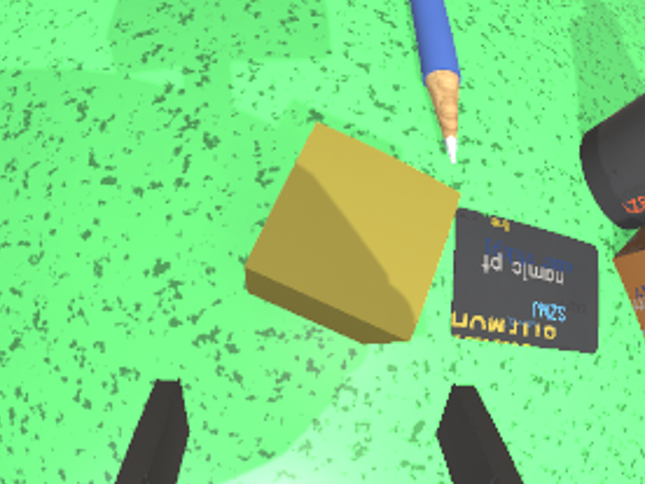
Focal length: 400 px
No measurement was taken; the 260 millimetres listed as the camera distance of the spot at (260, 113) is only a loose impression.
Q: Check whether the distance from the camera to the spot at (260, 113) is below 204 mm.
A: yes
